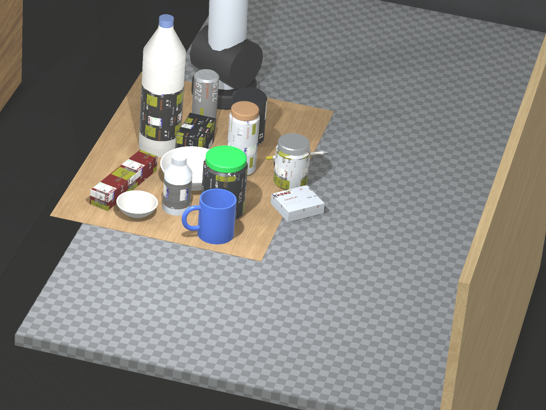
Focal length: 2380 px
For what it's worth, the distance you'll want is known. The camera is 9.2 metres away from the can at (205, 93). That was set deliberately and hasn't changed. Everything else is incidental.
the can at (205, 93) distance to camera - 9.2 metres
